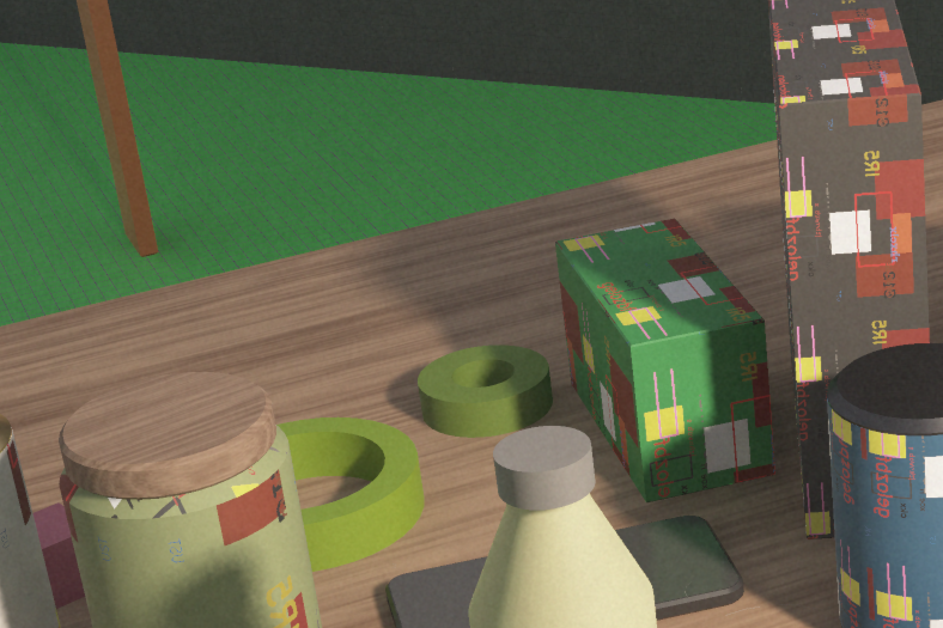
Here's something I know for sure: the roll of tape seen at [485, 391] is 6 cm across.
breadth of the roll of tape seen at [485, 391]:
6 cm.
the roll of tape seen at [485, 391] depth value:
101 cm.
